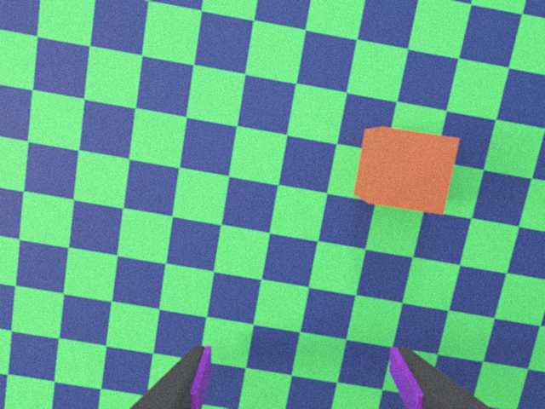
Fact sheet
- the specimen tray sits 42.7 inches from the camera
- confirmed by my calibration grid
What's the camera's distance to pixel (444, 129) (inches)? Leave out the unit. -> 5.7
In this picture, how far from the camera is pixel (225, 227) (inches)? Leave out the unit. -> 5.9
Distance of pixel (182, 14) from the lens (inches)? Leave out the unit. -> 5.4
